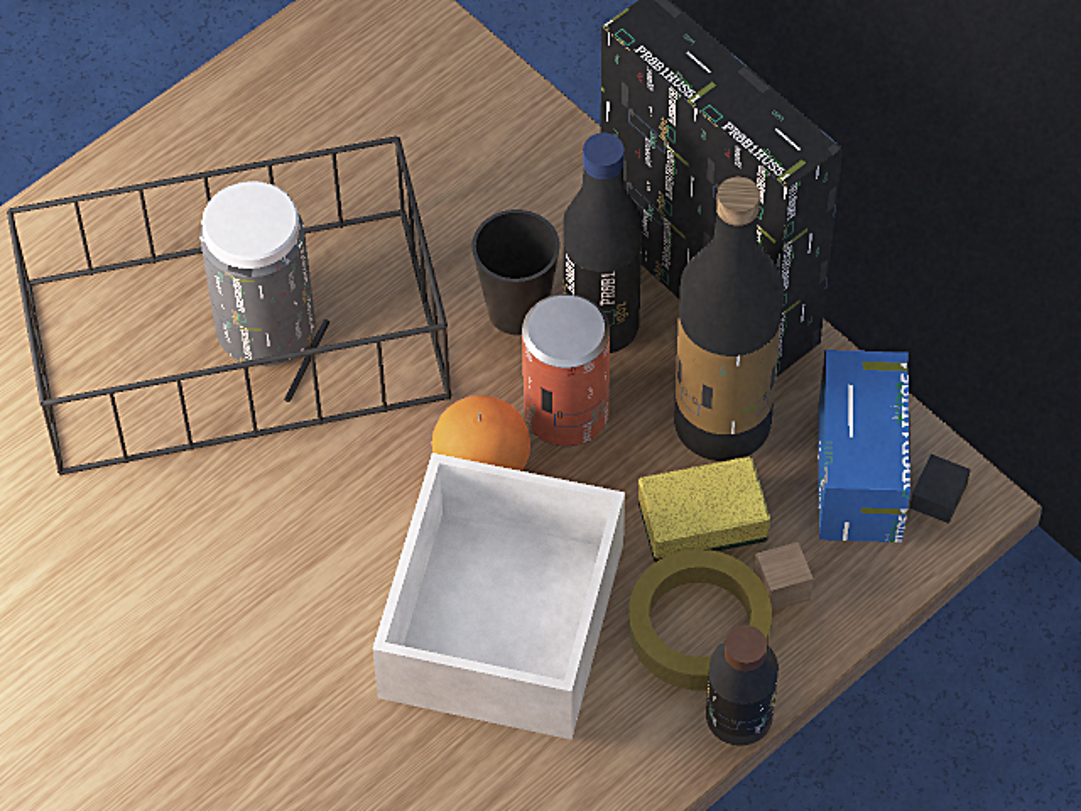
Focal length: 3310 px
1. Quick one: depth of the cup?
2.62 m
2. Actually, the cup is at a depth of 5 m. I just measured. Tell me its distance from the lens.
5 m
